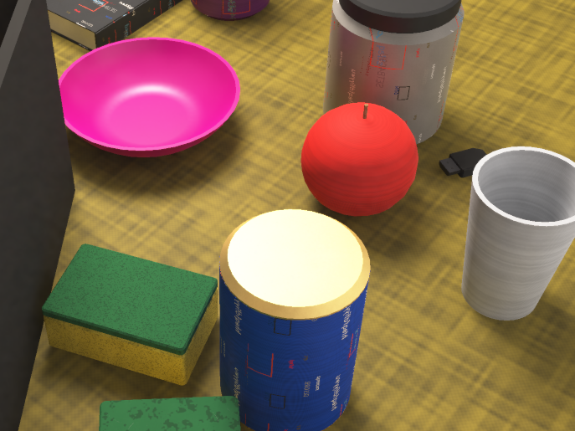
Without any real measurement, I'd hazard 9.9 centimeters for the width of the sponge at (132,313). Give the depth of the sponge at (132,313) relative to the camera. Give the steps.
True span ≈ 6.5 cm
Edges: (114, 364), (145, 260)
Span in the image = √((145 - 114)² + (364 - 260)²) = 109 px
Focal length ≈ 960 px
Distance from the camera = focal length · true span / span in the image = 960 · 6.5 / 109 = 57.2 cm
